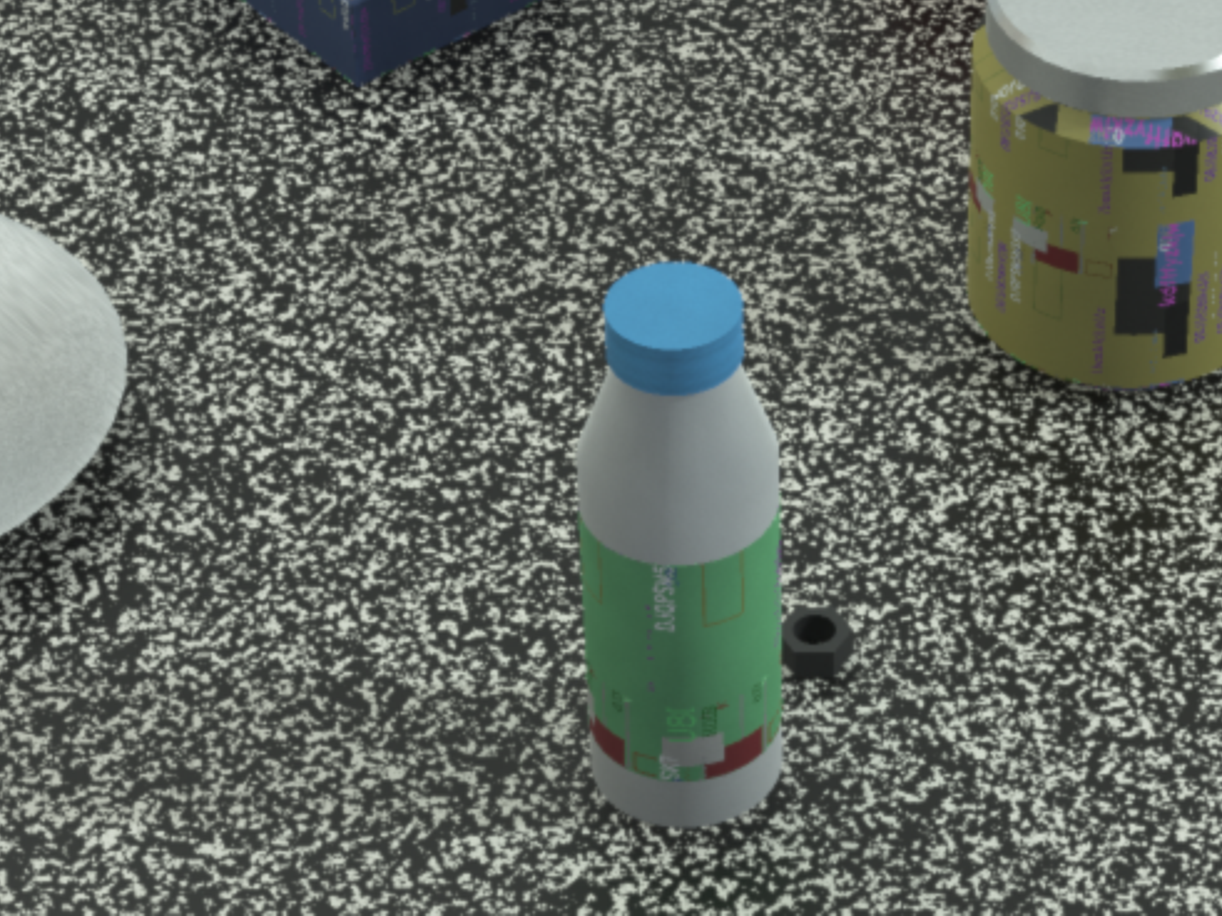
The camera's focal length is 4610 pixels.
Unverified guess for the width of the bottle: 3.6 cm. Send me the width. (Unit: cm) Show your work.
Distance from the camera ≈ 102.2 cm
Endpoints: (582, 546), (781, 541)
Size in the image = √((781 − 582)² + (546 − 541)²) = 199 px
Actual size = distance from the camera × size in the image / focal length = 102.2 × 199 / 4610 = 4.4 cm
